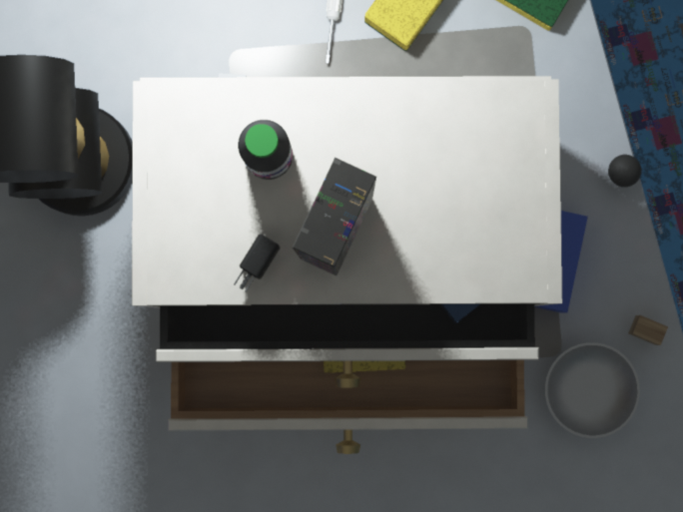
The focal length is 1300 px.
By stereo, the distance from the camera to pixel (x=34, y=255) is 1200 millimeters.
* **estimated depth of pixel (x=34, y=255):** 1200 millimeters
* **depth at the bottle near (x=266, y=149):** 914 millimeters
